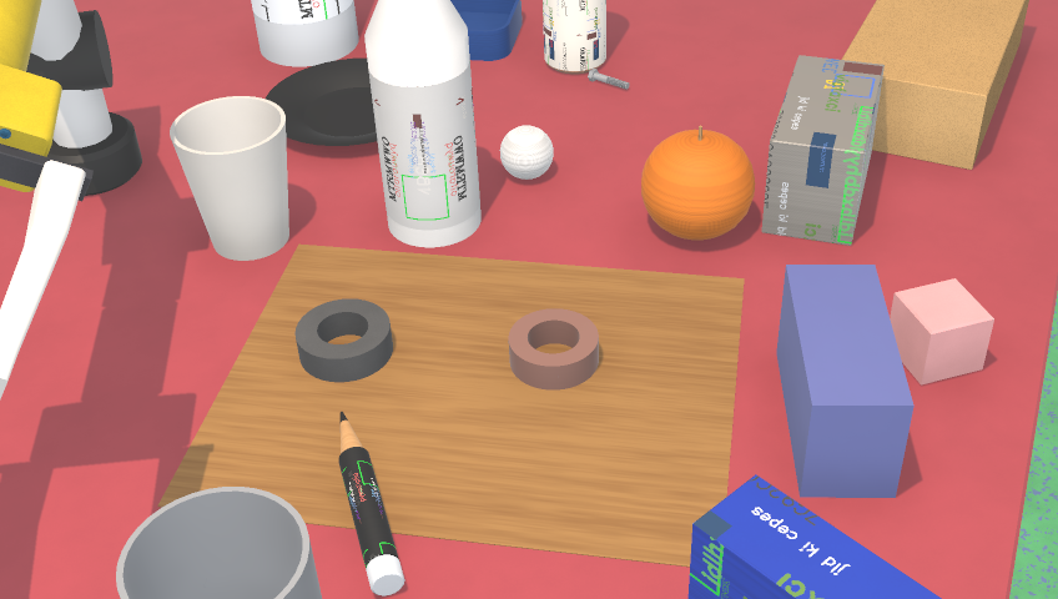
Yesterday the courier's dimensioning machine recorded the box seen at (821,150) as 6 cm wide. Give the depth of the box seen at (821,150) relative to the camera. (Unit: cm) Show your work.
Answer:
Real size = 6.0 cm (as stated)
Opposite edges: (770, 140), (870, 155)
Apparent size = √((870 − 770)² + (155 − 140)²) = 101 px
Focal length ≈ 1290 px
Depth = focal length × real size / apparent size = 1290 × 6.0 / 101 = 76.6 cm
